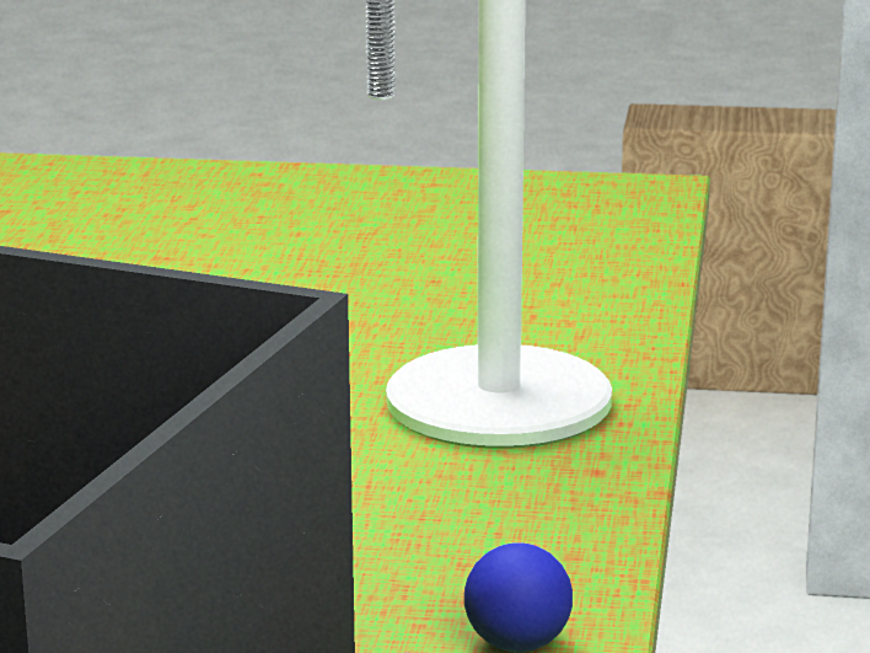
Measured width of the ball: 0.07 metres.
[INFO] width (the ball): 0.07 metres
